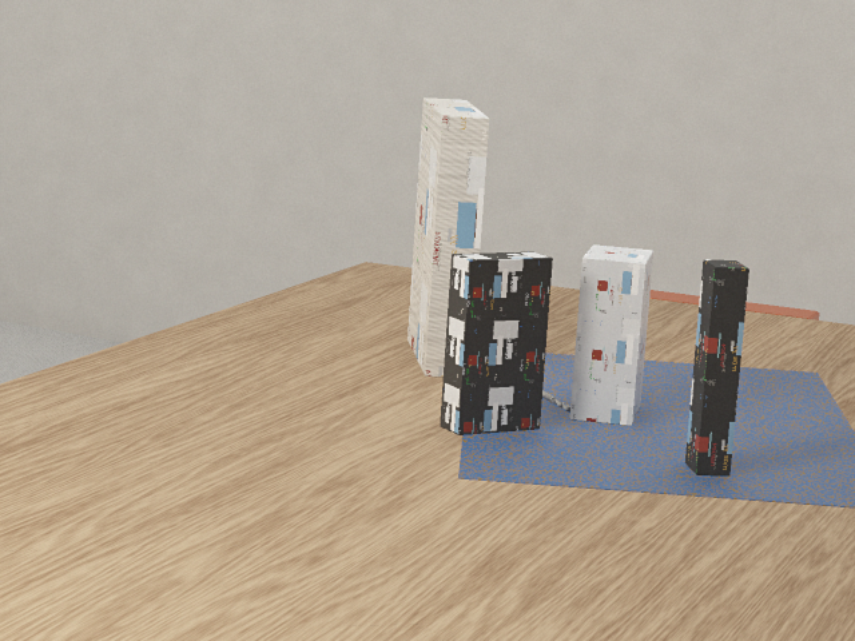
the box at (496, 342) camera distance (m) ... 2.24
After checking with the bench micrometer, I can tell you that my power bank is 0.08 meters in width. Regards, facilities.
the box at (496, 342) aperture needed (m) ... 0.1
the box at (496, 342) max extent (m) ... 0.18
